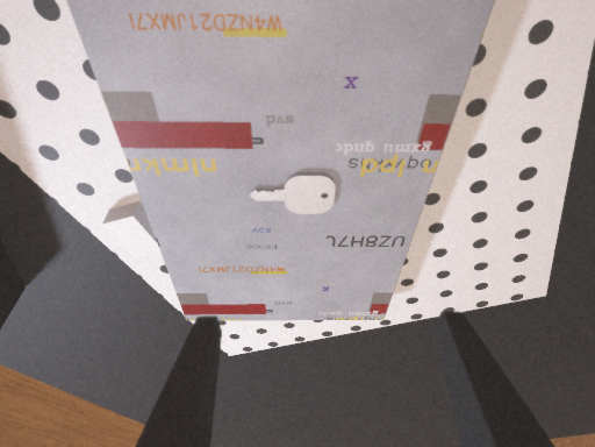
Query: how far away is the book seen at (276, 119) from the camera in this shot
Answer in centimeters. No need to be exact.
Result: Around 17 cm.
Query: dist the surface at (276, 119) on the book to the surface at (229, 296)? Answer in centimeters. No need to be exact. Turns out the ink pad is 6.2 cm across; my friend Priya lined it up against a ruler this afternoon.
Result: Around 15 cm.
